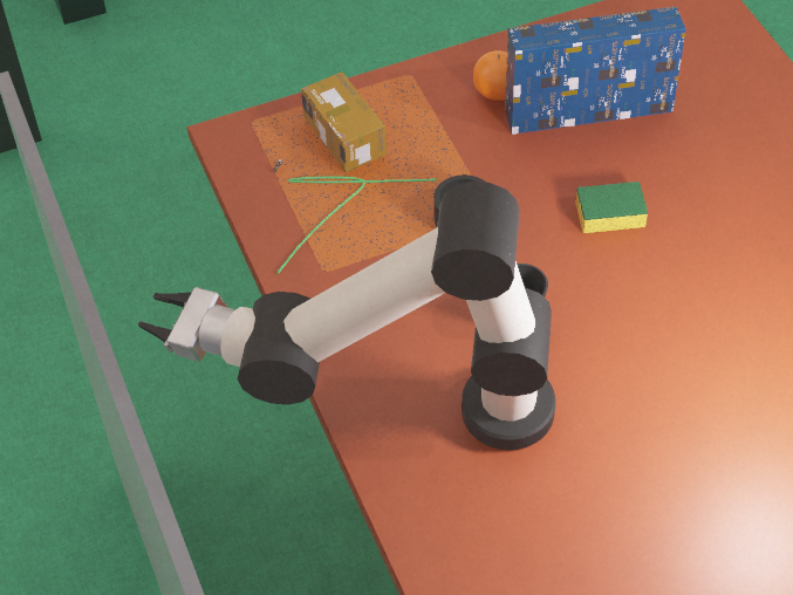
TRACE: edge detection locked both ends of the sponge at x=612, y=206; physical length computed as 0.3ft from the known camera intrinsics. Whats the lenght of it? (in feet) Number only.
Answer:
0.3
